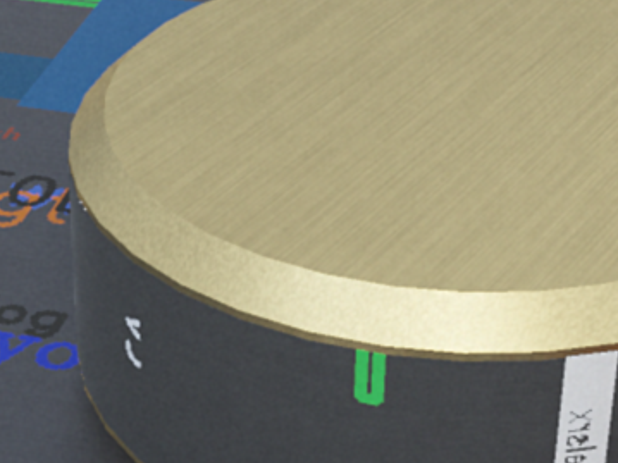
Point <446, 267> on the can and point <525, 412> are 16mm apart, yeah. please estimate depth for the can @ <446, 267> 188mm
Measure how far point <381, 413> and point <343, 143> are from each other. 35mm
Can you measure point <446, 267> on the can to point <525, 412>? 16mm
